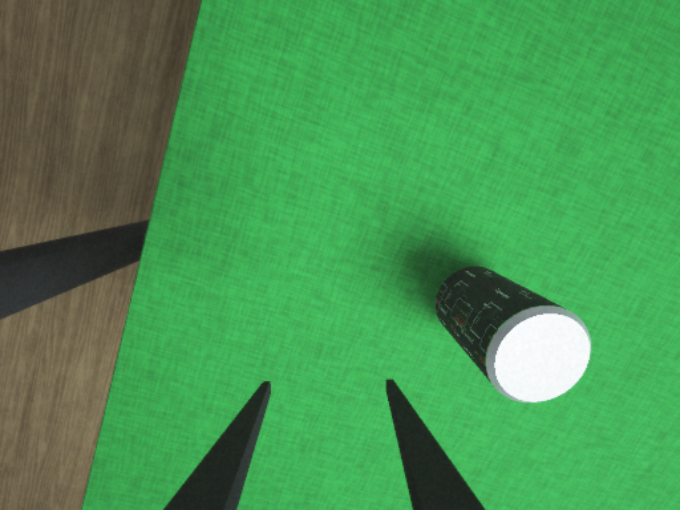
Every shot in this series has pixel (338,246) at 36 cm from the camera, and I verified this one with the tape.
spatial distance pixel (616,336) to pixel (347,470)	39 cm
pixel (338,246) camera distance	36 cm
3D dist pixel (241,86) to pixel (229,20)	6 cm
